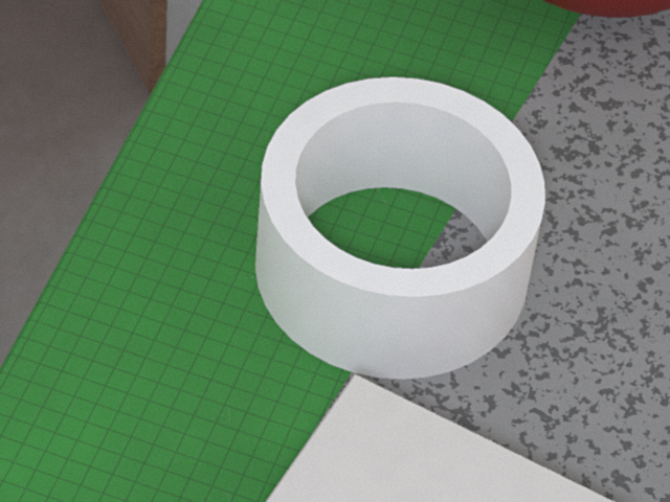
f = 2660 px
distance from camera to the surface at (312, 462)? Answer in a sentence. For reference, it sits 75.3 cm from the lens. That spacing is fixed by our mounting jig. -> Seen from the camera, the surface at (312, 462) lies at a depth of 75.3 cm.
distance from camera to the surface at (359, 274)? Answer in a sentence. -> The camera sees the surface at (359, 274) at a depth of 79 cm.
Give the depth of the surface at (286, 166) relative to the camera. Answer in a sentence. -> The surface at (286, 166) has a depth from the camera of 81.4 cm.
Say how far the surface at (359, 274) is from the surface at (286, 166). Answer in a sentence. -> The segment joining the surface at (359, 274) and the surface at (286, 166) has a length of 4.6 cm.
